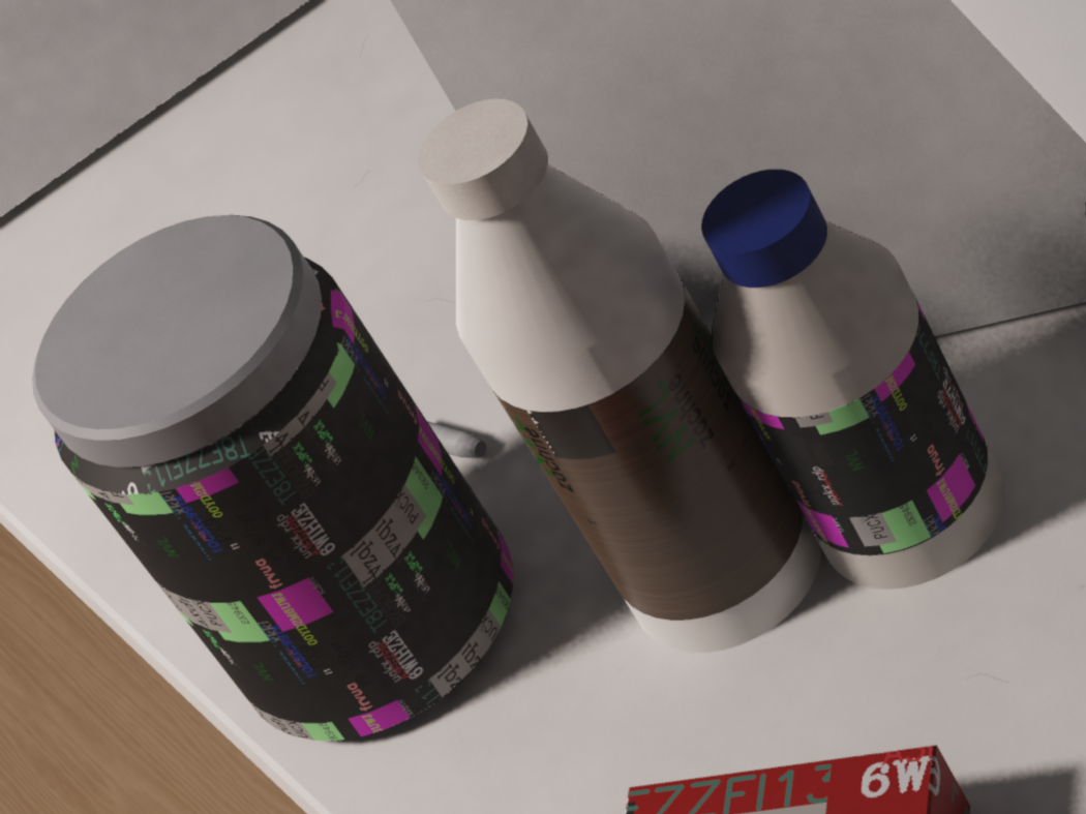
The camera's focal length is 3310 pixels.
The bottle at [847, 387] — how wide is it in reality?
53 mm.
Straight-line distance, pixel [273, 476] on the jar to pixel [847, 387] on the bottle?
154 mm.
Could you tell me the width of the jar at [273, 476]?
86 mm.
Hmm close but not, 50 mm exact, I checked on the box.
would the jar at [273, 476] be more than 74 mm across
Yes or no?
No.
